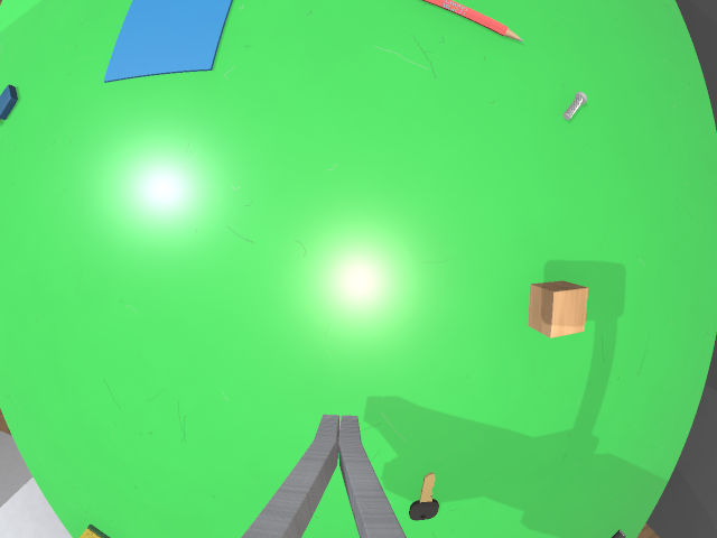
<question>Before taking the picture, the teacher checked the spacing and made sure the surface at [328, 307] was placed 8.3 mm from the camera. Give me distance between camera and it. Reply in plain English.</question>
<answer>8.3 mm can't be right. It looks like about 160 mm.</answer>
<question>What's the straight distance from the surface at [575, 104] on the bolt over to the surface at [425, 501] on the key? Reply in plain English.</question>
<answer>About 264 mm.</answer>
